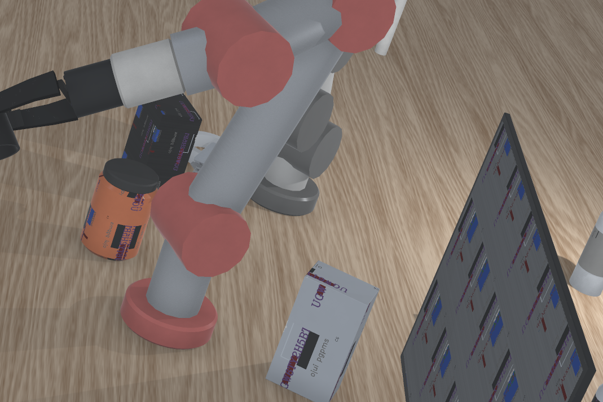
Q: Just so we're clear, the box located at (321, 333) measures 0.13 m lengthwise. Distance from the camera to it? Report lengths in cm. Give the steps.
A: True size ≈ 13.0 cm (given)
Edges: (296, 393), (346, 273)
Size in the image = sqrt((346 - 296)^2 + (393 - 273)^2) = 130 px
Focal length ≈ 1520 px
Depth = focal length * true size / size in the image = 1520 * 13.0 / 130 = 152.0 cm
